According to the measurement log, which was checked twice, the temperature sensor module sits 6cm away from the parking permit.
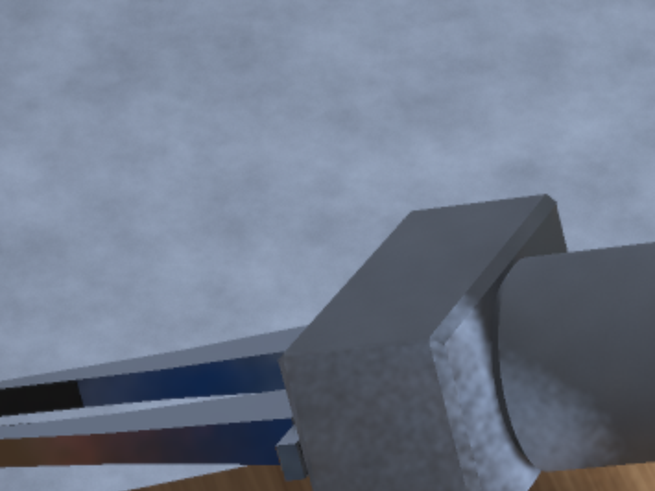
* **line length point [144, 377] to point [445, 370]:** 12.4cm
